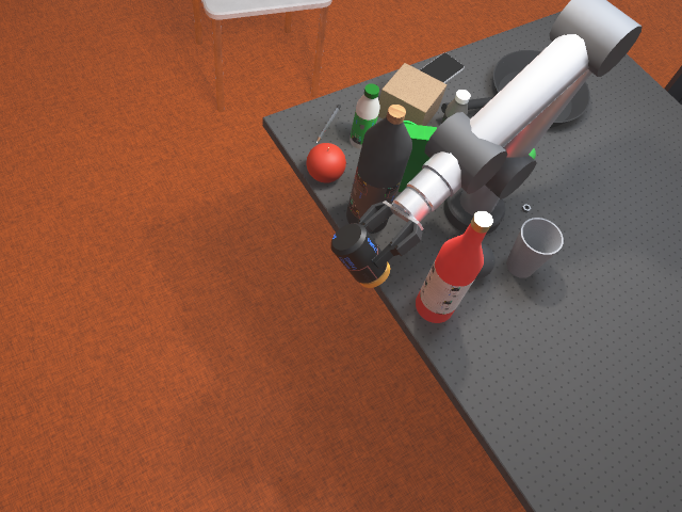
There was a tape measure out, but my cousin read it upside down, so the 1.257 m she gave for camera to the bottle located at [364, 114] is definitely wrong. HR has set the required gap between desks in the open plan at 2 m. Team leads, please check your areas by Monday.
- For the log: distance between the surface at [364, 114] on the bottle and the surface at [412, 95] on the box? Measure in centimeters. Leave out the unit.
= 14.9
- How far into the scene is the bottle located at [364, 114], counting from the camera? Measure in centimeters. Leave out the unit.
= 131.8
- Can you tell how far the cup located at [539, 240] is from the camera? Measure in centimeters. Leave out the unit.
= 126.7
